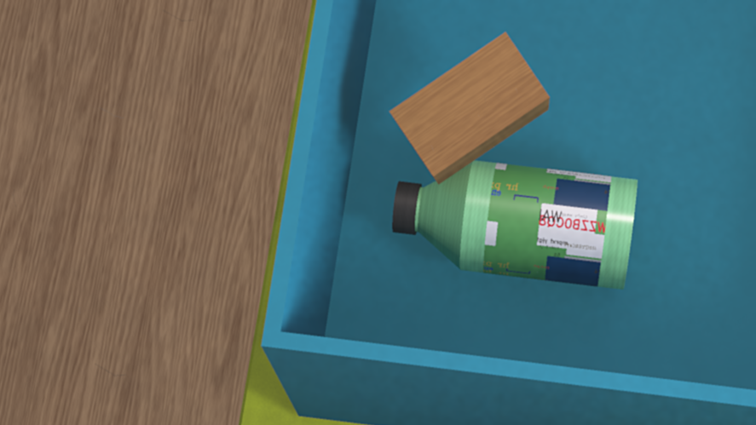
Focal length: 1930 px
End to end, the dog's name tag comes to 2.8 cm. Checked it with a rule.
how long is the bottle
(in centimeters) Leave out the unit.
13.7

